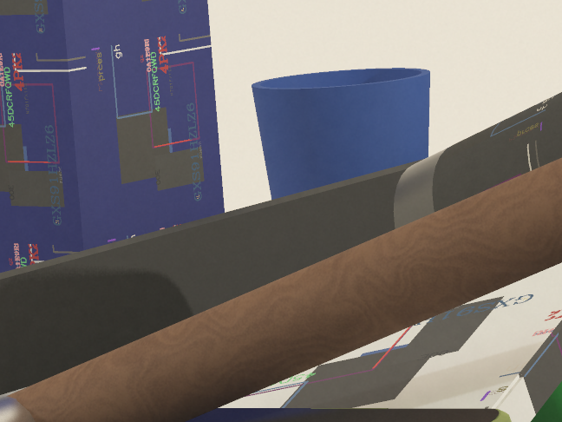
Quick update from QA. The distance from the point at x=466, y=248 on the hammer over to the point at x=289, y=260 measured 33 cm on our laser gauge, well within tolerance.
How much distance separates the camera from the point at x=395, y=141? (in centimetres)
approximately 152 cm
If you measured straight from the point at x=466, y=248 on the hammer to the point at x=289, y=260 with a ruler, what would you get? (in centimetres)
33 cm
